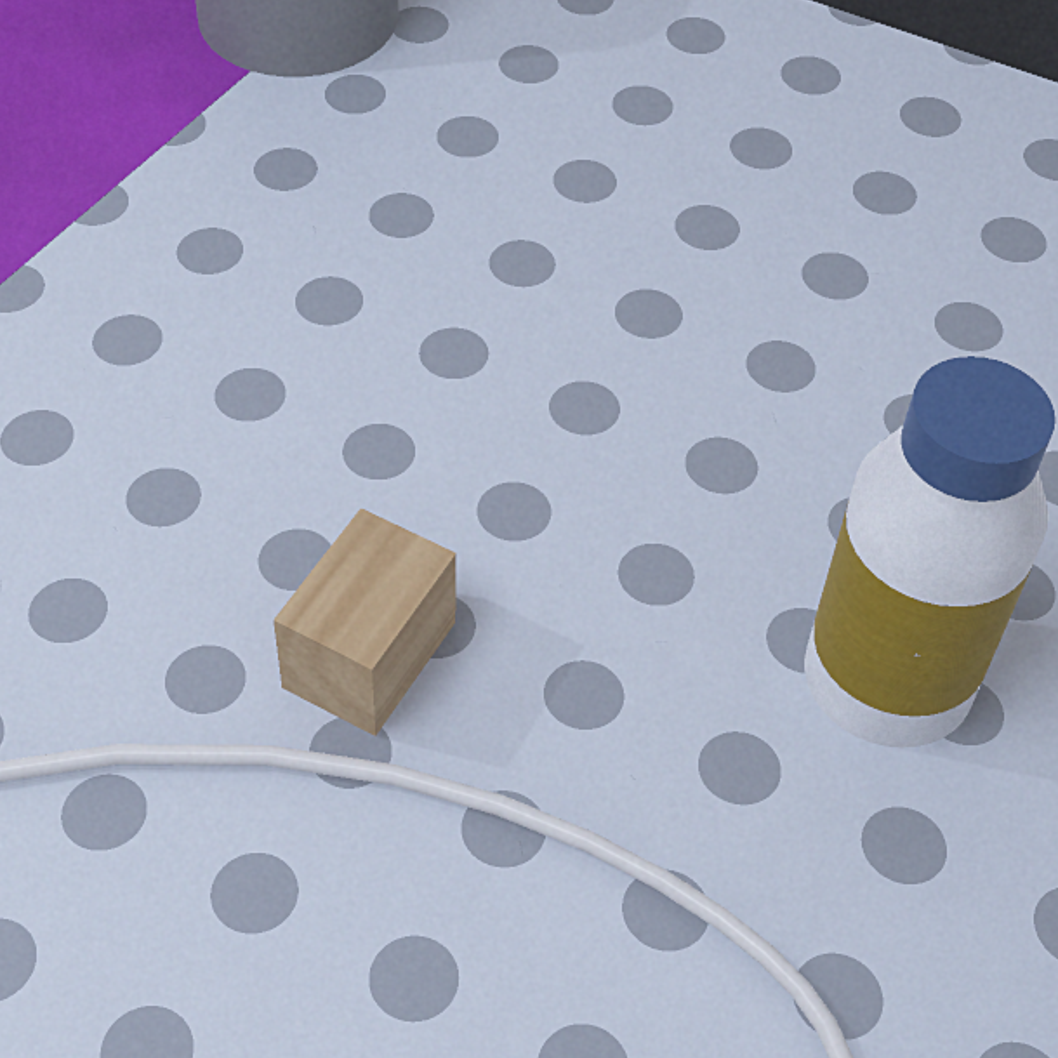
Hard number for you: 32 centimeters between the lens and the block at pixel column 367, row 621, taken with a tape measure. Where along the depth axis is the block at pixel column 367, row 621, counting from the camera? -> 32 centimeters.
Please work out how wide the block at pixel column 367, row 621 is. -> 2.8 centimeters.
